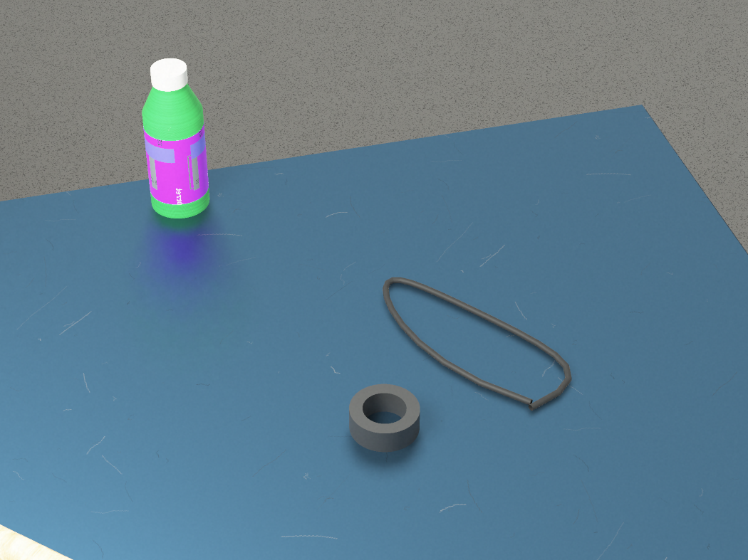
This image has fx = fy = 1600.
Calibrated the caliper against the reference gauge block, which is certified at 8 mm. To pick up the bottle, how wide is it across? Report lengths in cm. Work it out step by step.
Depth ≈ 133.7 cm
Opposite edges: (145, 140), (204, 135)
Size in pixels = sqrt((204 - 145)^2 + (140 - 135)^2) = 59 px
True size = depth * size in pixels / focal length = 133.7 * 59 / 1600 = 4.9 cm
